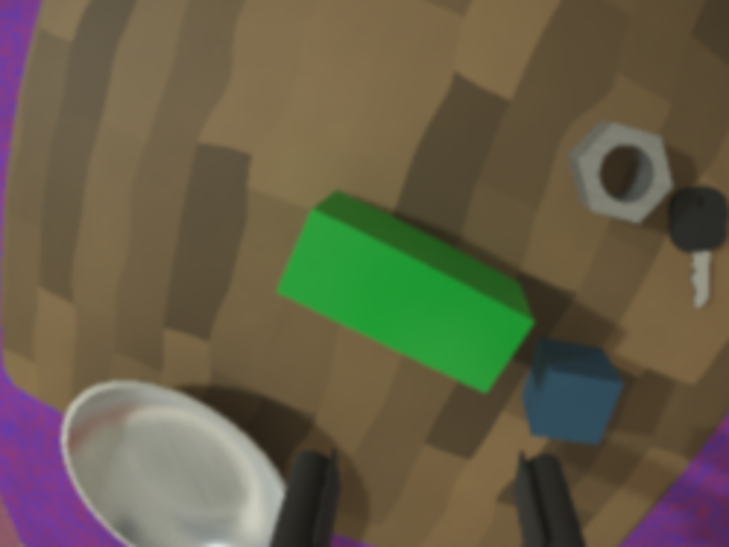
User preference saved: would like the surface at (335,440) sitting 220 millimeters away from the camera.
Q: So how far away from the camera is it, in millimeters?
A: 228 millimeters
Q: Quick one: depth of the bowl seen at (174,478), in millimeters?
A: 249 millimeters
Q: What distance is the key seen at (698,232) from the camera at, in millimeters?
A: 169 millimeters
